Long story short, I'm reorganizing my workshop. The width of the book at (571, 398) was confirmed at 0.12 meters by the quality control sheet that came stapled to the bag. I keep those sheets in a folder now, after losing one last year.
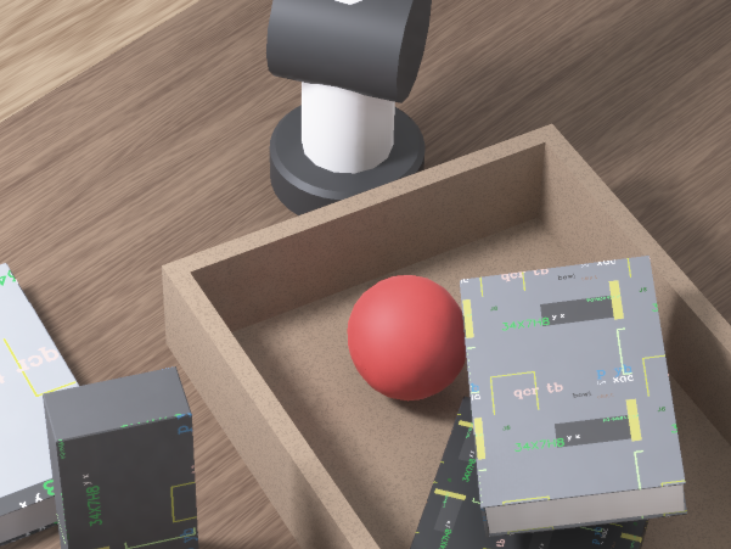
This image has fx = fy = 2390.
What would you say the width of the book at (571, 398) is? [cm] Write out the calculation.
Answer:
Real span = 12.0 cm (from the question)
So the width is 12.0 cm.
